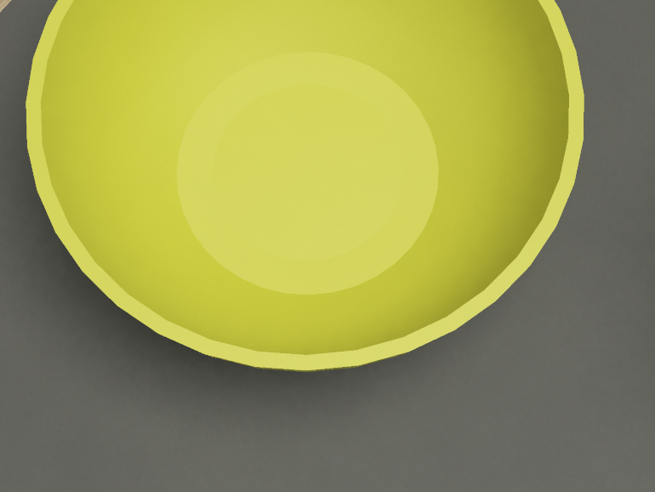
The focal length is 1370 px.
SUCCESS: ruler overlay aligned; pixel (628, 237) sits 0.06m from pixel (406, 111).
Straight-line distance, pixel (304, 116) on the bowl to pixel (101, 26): 0.05m.
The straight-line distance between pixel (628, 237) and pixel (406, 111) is 0.06m.
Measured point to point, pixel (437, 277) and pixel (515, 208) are 0.02m apart.
